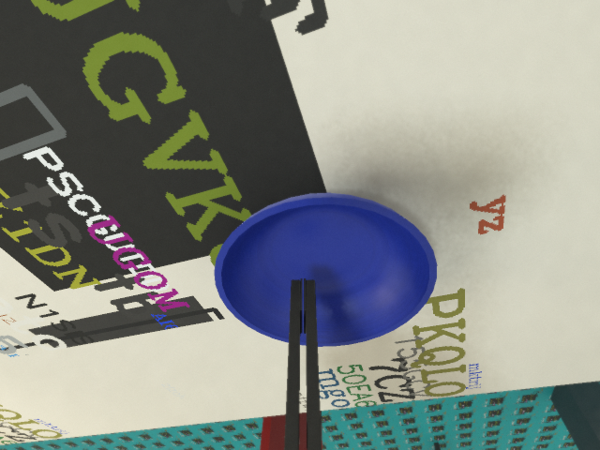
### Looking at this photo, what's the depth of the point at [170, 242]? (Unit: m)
Approx. 0.161 meters.

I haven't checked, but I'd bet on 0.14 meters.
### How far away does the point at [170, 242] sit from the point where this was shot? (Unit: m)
Approx. 0.161 meters.

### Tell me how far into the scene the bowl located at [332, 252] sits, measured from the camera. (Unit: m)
Approx. 0.157 meters.

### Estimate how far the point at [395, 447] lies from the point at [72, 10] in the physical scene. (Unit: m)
Approx. 2.636 meters.

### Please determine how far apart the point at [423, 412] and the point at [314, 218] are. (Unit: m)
Approx. 2.043 meters.

